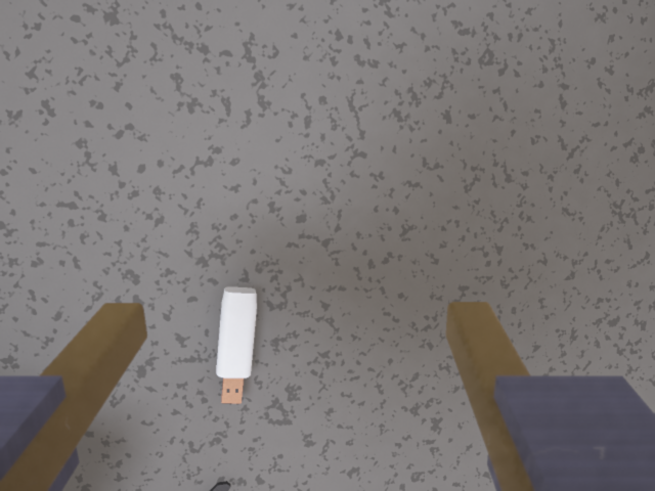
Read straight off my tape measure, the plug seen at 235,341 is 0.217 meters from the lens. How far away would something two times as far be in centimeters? 43.4 cm
